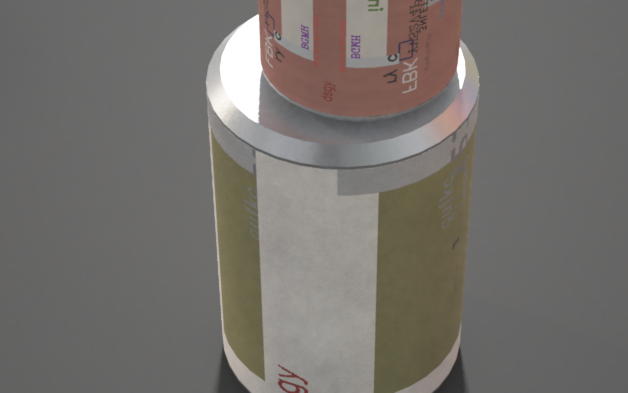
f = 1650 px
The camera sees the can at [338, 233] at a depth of 436 mm.
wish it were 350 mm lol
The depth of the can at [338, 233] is 436 mm.
